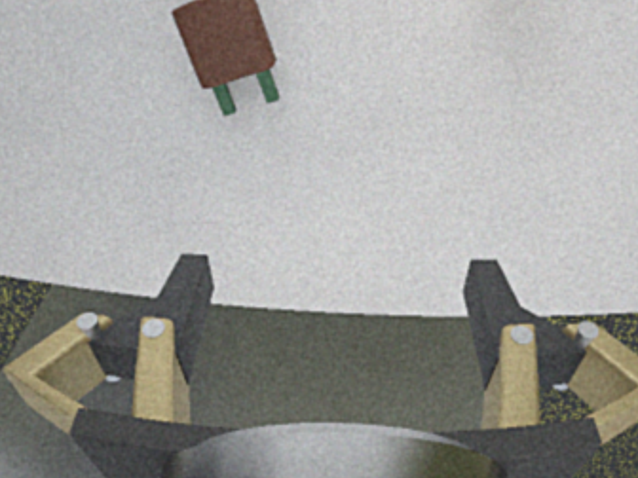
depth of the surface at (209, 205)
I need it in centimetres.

26.7 centimetres.

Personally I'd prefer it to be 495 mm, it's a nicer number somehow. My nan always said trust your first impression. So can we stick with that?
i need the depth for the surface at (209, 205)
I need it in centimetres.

26.7 centimetres.

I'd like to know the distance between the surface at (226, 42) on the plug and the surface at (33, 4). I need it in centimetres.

11 centimetres.

